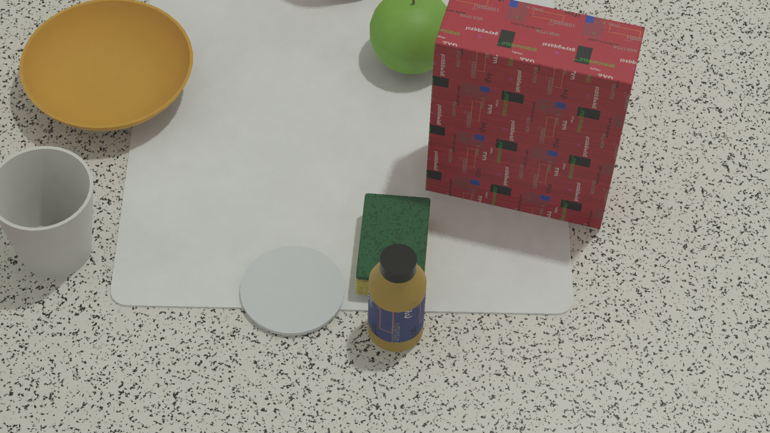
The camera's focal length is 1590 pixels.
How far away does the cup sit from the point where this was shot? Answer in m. Approx. 1.41 m
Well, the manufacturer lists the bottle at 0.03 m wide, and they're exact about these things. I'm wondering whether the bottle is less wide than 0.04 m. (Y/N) Y
